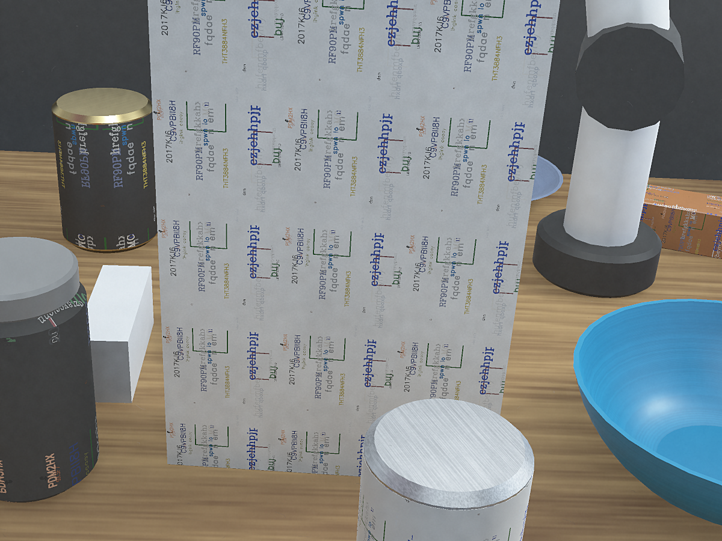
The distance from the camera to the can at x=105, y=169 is 29.1 inches.
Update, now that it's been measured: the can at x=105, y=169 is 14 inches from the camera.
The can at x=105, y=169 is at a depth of 14 inches.
